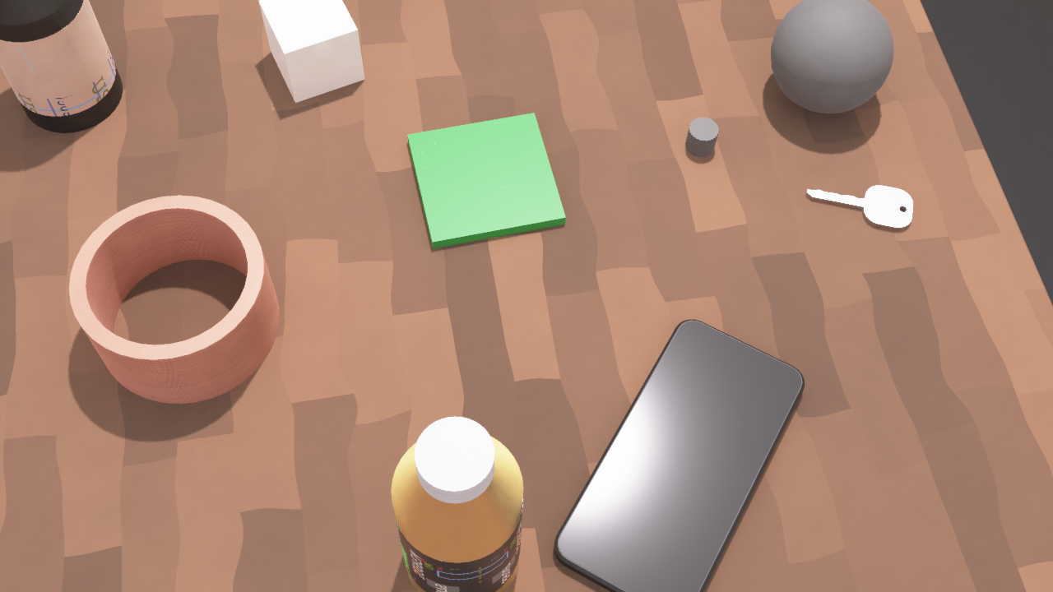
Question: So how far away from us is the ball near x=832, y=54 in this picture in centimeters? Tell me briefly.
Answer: About 63.5 cm.

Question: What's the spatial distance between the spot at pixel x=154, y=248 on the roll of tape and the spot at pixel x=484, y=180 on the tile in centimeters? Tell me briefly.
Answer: Estimated: 17.7 cm.

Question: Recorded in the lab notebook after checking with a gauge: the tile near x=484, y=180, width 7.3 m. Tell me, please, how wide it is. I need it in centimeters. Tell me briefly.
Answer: 7.3 m can't be right. It looks like about 7.3 cm.

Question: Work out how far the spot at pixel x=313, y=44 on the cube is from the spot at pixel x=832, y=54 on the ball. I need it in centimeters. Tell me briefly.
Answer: Approximately 27.9 cm.

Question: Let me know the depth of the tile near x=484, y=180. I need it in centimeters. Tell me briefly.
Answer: It's roughly 65.1 cm from the lens.

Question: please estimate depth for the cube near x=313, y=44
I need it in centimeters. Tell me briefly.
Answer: Approximately 65 cm.

